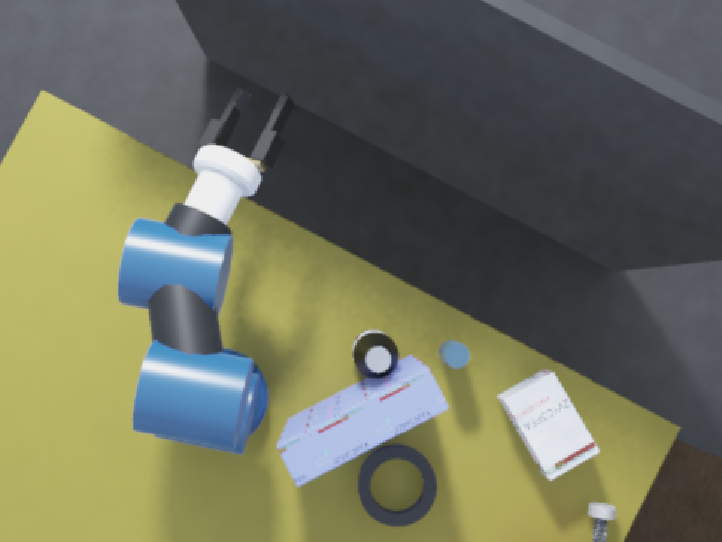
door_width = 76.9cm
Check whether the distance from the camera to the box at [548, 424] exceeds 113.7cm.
yes

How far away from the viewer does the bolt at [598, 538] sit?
around 142.9cm

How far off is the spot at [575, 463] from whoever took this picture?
around 139.4cm

